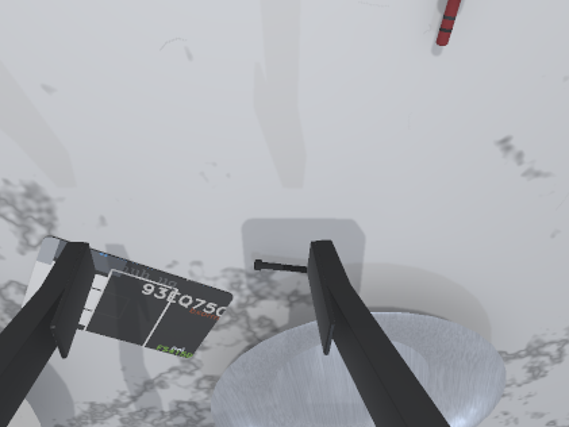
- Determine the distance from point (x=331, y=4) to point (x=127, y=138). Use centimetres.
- Around 8 cm
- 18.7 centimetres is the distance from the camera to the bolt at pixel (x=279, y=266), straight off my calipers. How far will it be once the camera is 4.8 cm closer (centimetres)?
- 13.9 cm
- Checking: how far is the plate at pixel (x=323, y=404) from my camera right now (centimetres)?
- Around 25.9 cm
